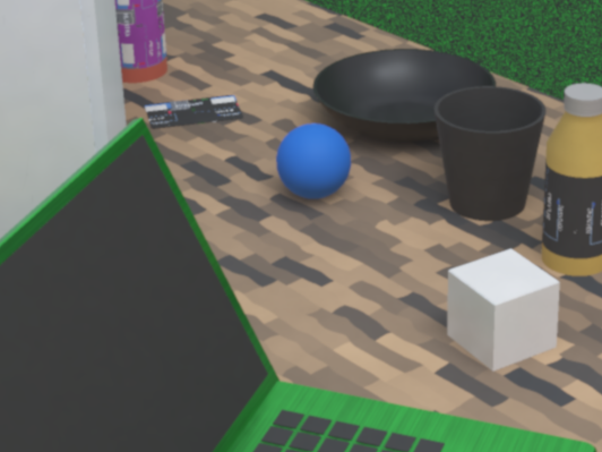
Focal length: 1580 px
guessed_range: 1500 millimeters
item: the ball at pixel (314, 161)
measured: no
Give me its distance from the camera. 1280 millimeters
